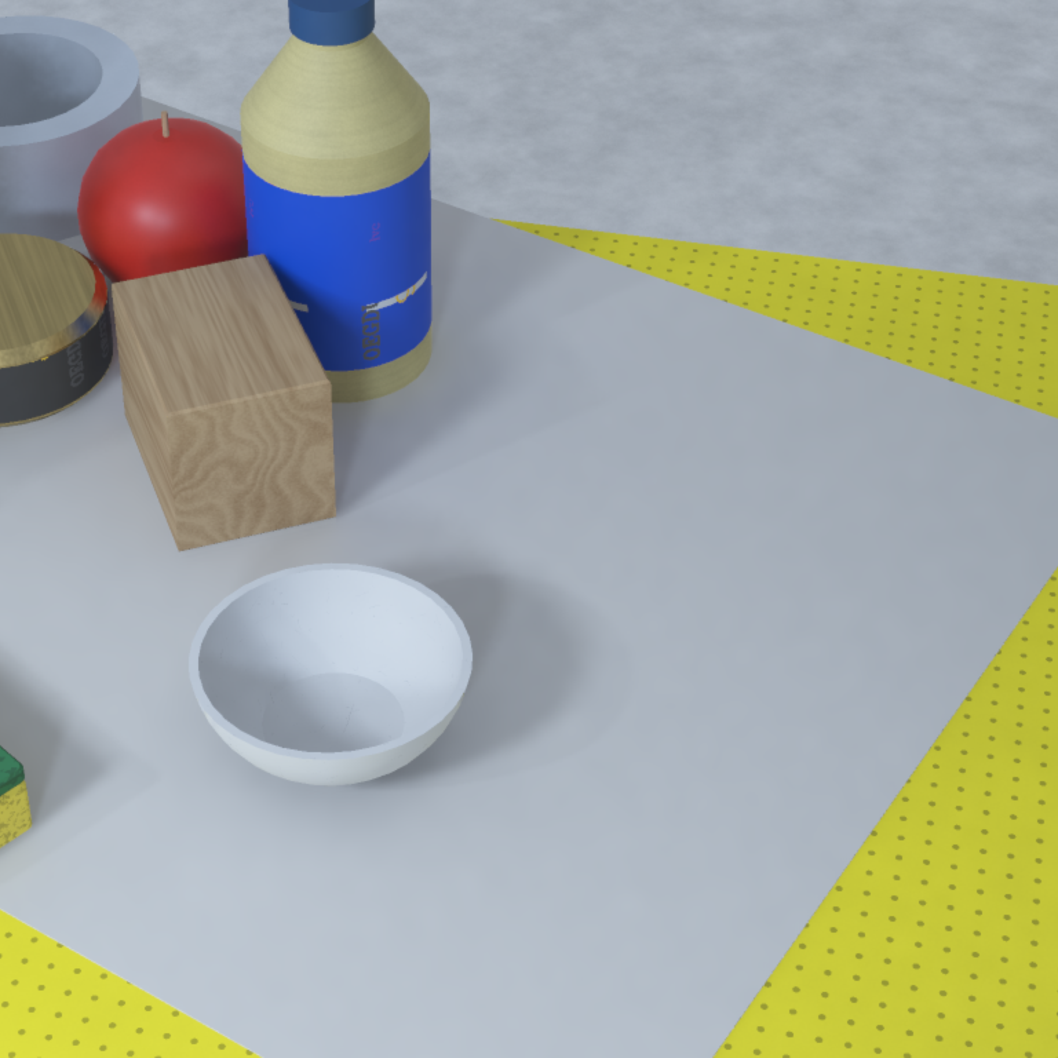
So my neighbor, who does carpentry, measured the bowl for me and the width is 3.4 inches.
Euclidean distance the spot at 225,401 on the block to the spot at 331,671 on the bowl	3.8 inches
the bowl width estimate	3.4 inches
